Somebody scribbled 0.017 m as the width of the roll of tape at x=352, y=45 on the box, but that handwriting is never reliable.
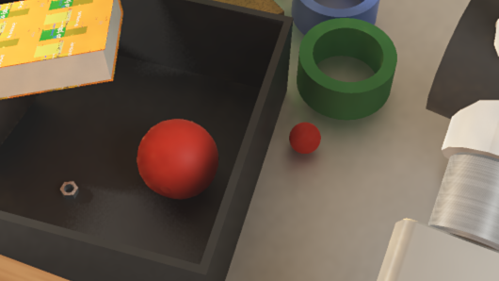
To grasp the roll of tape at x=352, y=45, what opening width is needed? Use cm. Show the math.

Distance from the camera ≈ 101.4 cm
Endpoints: (299, 59), (393, 78)
Size in the image = sqrt((393 - 299)^2 + (78 - 59)^2) = 96 px
Focal length ≈ 950 px
True size = distance from the camera * size in the image / focal length = 101.4 * 96 / 950 = 10.2 cm
